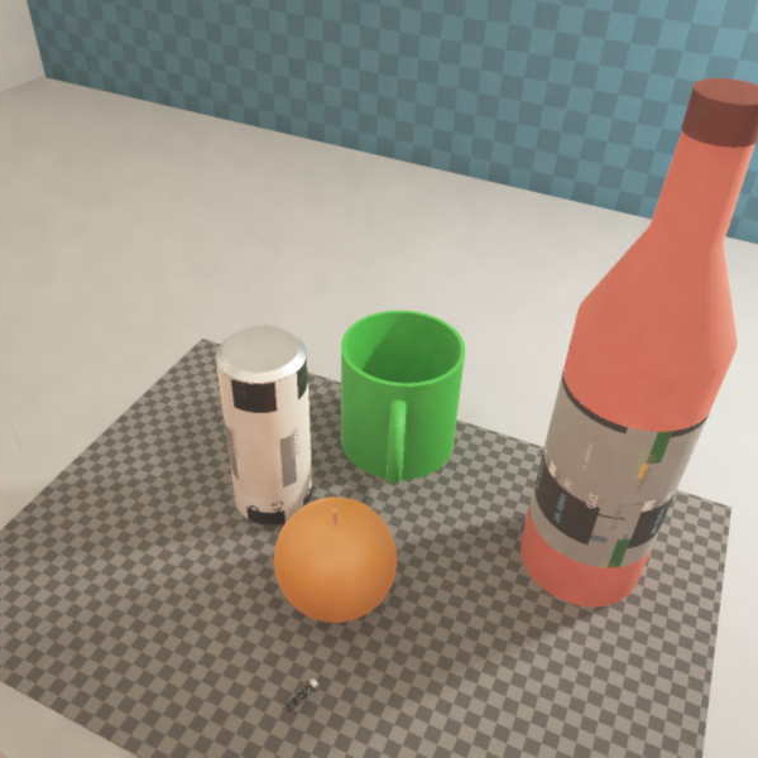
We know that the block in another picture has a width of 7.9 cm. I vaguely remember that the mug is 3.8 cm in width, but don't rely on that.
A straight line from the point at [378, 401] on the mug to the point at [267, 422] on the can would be 8.7 cm long.
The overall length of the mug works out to 12.2 cm.
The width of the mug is 8.1 cm.
